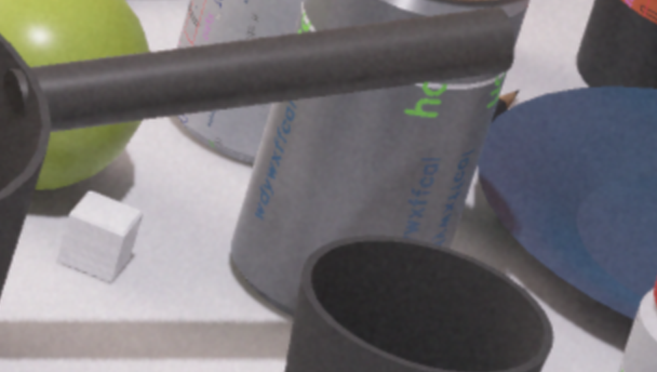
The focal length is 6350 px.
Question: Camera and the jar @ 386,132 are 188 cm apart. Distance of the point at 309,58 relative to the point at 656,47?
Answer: Roughly 29 cm

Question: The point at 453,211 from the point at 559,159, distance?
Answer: Roughly 13 cm

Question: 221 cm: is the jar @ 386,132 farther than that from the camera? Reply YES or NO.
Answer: NO

